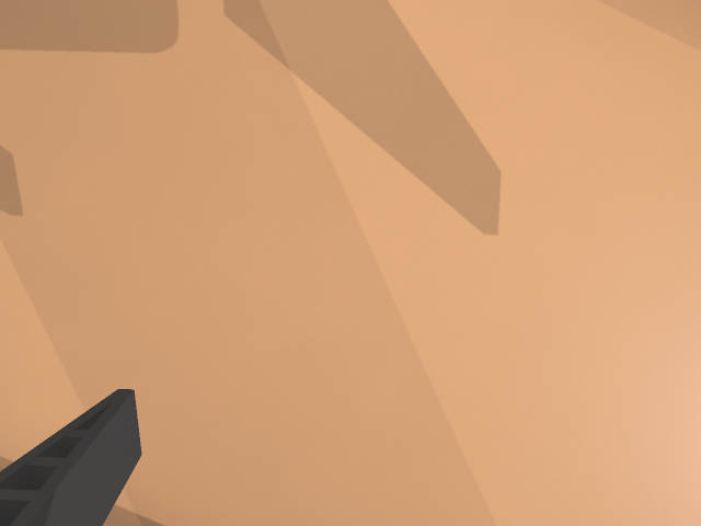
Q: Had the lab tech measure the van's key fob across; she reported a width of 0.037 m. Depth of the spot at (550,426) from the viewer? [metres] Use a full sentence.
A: The range from the camera to the spot at (550,426) is 0.151 m.
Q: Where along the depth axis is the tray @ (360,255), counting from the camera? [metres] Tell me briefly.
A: The tray @ (360,255) sits 0.142 m from the camera.
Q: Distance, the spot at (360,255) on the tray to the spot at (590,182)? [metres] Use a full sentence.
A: Measured in 3D, the distance from the spot at (360,255) on the tray to the spot at (590,182) is 0.051 m.
